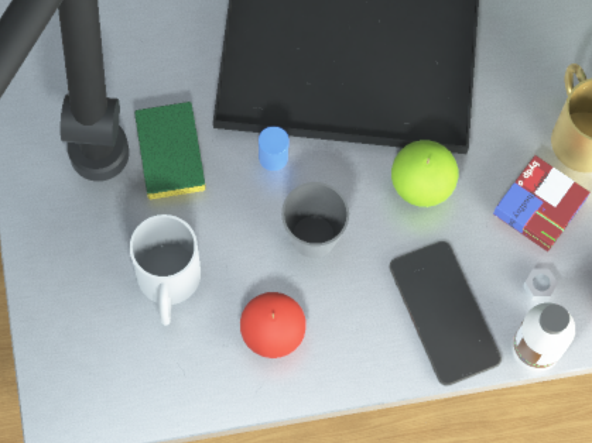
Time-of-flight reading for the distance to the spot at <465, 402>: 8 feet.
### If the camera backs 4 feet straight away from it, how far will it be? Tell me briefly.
That would be 12 feet.

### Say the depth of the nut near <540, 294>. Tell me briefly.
6 feet from the camera.

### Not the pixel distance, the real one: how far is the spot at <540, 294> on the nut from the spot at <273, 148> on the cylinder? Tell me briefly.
It comes to 1 foot.

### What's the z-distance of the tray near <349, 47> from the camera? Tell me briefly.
The camera is 6 feet from the tray near <349, 47>.

